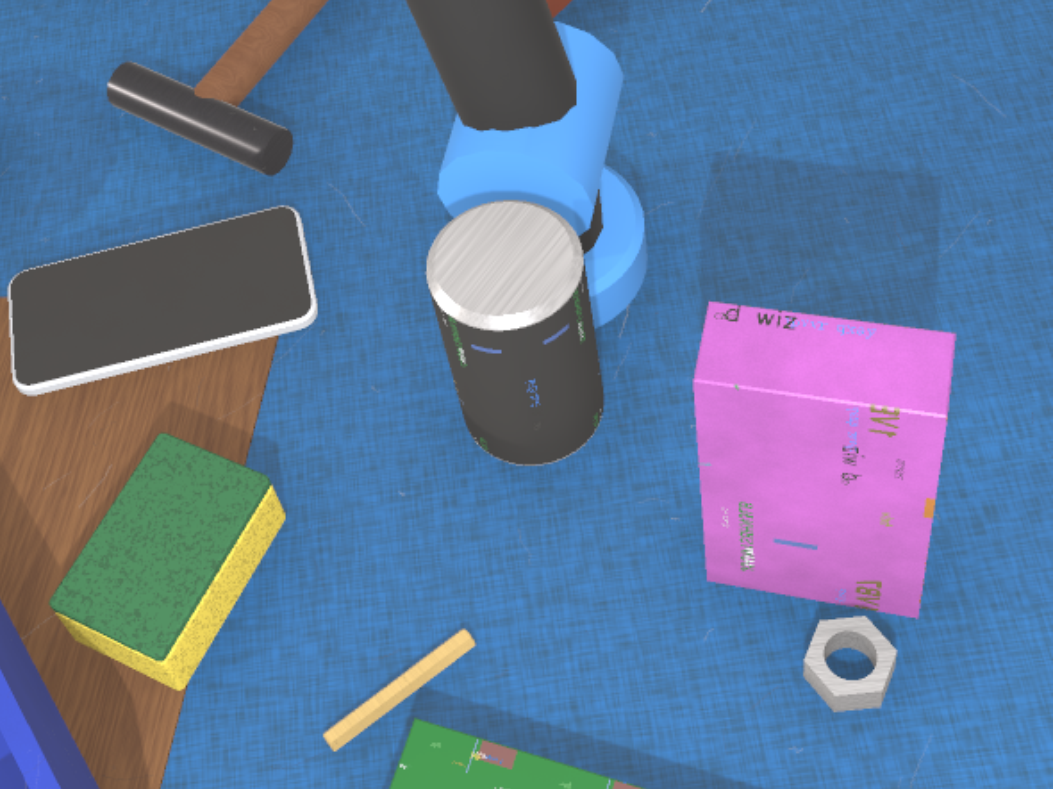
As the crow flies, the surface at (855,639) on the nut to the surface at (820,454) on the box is 12 centimetres.
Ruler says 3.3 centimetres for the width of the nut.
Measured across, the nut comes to 3.3 centimetres.
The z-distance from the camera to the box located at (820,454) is 66 centimetres.
